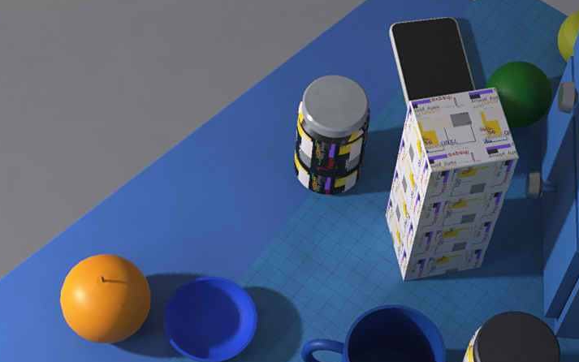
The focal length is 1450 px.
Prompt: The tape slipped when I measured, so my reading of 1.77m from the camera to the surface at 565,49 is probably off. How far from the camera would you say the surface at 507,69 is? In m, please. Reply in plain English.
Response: It's 1.44m away.

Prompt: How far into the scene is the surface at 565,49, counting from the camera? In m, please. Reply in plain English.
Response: About 1.49m from the camera.

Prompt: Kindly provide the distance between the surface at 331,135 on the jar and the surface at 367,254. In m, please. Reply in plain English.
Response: Around 0.14m, point to point.

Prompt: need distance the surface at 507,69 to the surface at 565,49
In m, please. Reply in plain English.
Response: About 0.09m, straight-line.

